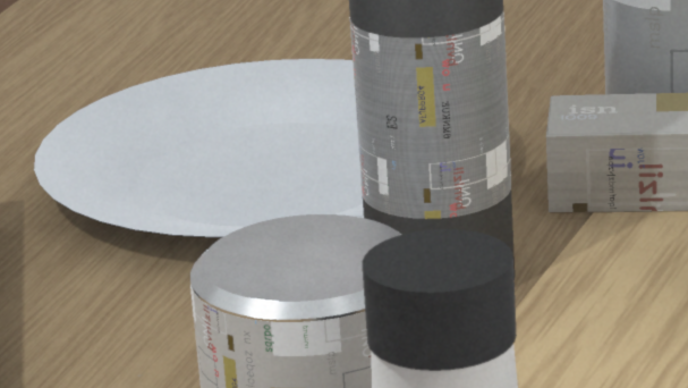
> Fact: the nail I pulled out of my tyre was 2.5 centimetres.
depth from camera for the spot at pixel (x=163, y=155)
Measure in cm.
117.5 centimetres
